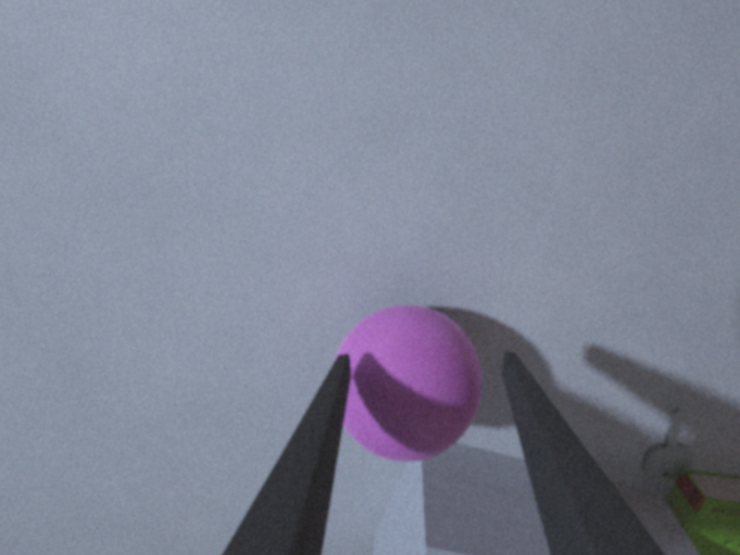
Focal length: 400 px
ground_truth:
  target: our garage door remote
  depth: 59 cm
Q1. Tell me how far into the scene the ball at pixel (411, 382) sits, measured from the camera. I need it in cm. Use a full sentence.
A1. The ball at pixel (411, 382) has a depth from the camera of 15 cm.

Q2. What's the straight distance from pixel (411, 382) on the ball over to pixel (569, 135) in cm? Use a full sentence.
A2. The distance from pixel (411, 382) on the ball to pixel (569, 135) is 12.2 cm.

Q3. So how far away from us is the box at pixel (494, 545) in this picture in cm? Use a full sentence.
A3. The camera depth at the box at pixel (494, 545) is 19.1 cm.

